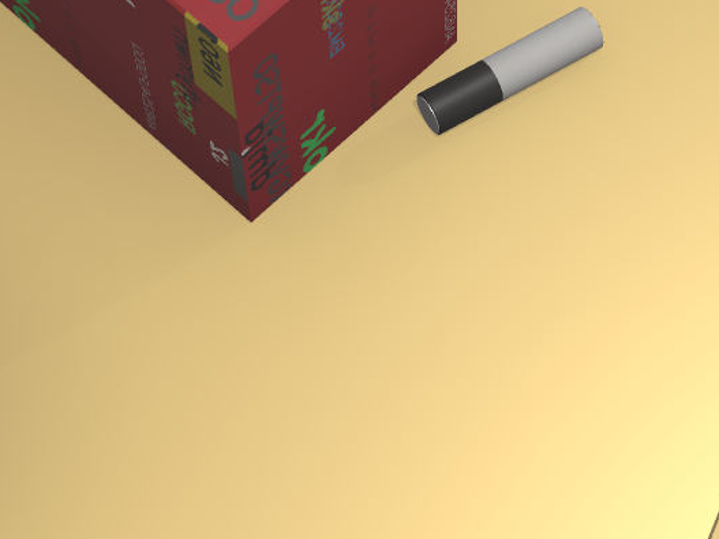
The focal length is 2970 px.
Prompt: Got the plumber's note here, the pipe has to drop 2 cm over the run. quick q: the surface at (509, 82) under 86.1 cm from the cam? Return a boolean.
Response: true

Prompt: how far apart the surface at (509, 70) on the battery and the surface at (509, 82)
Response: roughly 0.3 cm

